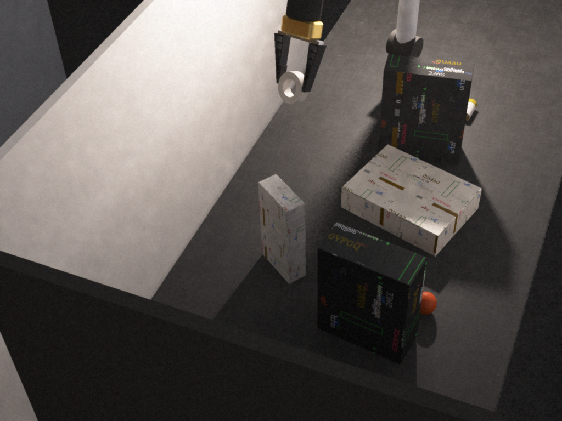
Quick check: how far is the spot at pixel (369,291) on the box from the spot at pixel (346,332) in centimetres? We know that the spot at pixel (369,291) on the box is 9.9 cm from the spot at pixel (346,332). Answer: That's given as 9.9 cm.
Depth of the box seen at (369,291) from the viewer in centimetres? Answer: Depth: 100.5 cm.
